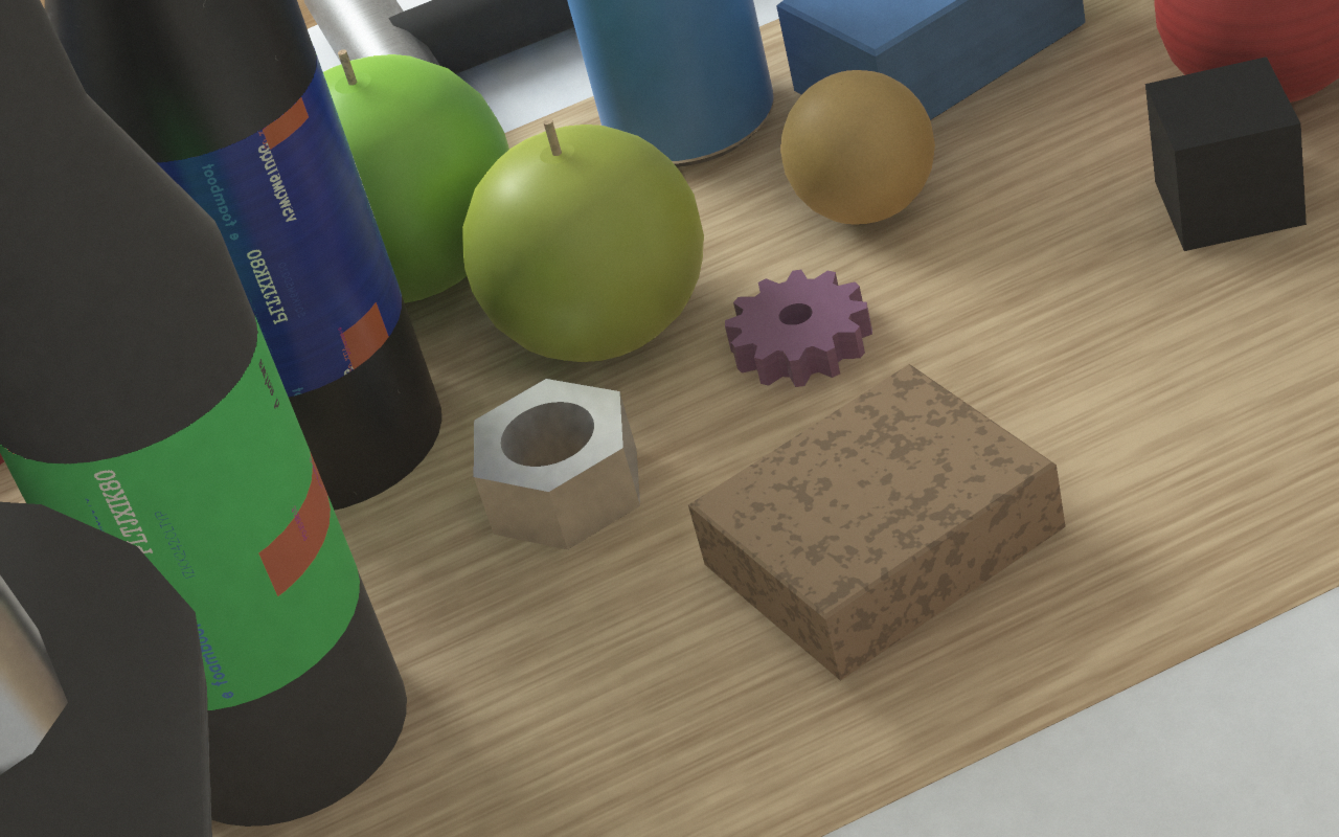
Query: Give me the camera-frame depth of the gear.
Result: ~25.9in
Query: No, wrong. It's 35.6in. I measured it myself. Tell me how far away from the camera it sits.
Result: 35.6in
